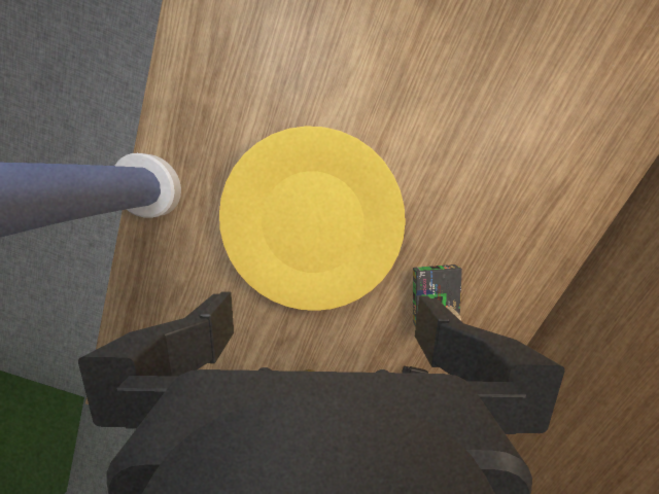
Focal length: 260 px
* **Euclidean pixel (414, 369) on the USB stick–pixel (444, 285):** 17 cm
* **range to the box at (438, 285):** 40 cm
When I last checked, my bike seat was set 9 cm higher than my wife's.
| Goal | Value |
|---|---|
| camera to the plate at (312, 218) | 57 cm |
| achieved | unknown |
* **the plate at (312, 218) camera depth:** 39 cm
